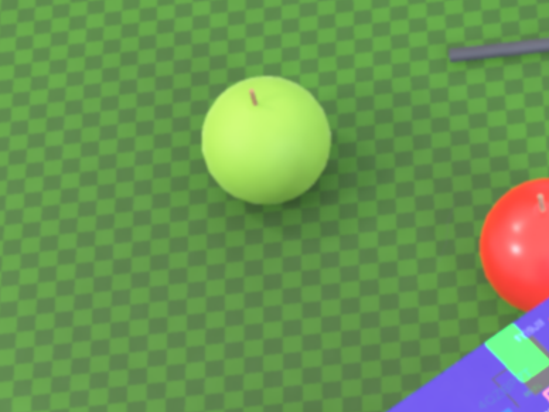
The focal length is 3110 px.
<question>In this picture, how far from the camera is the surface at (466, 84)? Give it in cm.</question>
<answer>Approximately 149 centimeters</answer>
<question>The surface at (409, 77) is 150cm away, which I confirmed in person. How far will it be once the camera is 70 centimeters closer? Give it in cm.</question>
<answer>80 centimeters</answer>
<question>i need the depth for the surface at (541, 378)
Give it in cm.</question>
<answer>Approximately 112 centimeters</answer>
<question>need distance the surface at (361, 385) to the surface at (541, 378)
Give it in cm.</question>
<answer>Approximately 28.6 centimeters</answer>
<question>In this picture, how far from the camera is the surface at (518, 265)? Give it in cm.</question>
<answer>Approximately 136.6 centimeters</answer>
